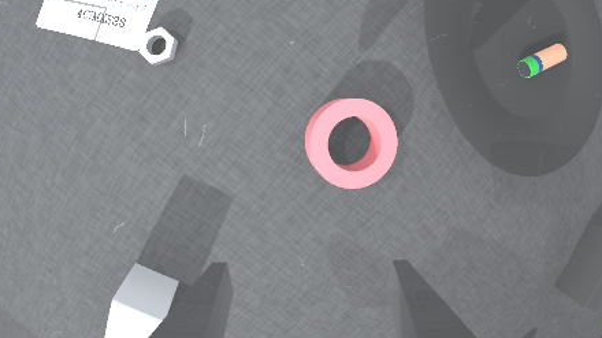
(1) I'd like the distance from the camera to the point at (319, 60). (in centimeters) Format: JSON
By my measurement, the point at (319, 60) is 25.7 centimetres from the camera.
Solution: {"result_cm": 25.7}
